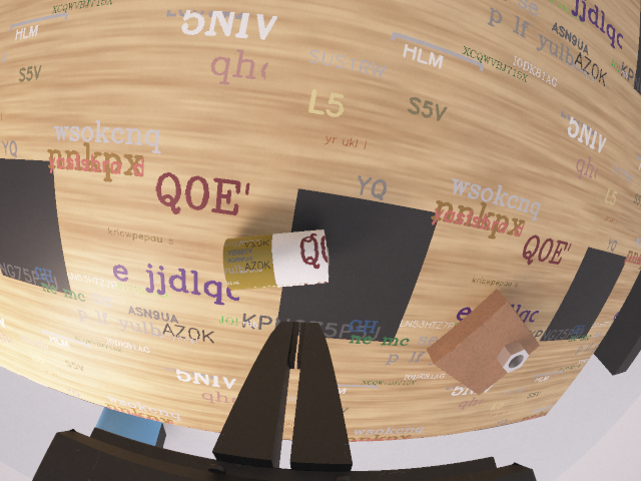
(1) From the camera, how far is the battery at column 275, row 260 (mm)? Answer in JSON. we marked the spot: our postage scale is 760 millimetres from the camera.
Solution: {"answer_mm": 181}
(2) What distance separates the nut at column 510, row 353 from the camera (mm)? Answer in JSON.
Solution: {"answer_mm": 238}
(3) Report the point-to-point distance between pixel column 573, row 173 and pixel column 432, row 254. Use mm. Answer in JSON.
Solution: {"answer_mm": 145}
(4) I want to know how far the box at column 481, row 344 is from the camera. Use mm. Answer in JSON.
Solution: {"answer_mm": 242}
